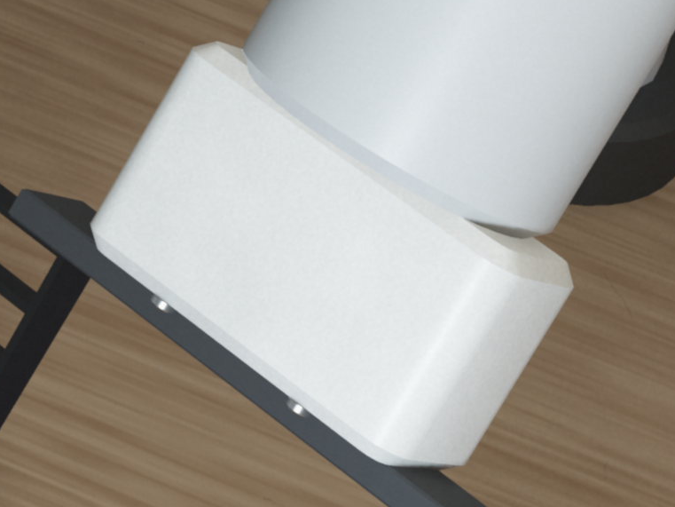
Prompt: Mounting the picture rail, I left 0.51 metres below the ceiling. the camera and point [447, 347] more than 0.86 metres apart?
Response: No

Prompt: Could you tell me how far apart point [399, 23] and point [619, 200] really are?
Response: 0.48 metres

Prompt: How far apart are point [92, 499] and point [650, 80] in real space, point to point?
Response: 0.23 metres

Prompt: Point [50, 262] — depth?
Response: 0.98 metres

